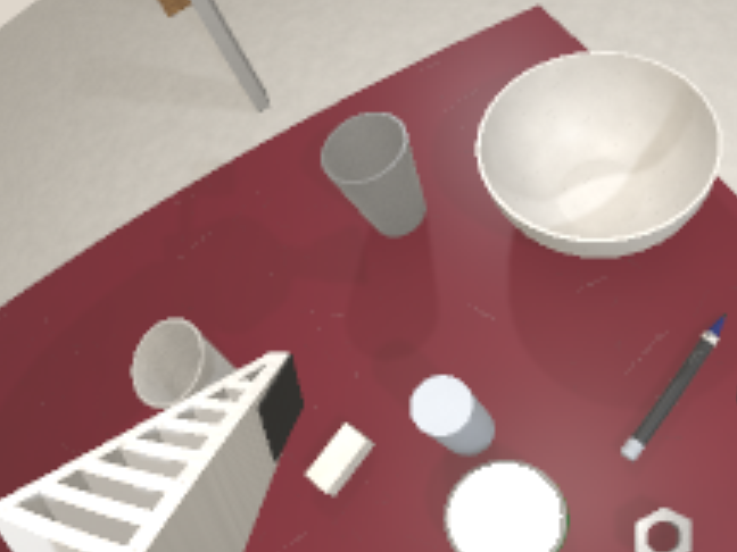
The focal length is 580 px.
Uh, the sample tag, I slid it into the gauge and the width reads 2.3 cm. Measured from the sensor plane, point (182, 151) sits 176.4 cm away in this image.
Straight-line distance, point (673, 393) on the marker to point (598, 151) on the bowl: 20.1 cm.
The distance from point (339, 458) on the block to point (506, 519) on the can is 11.6 cm.
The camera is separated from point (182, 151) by 176.4 cm.
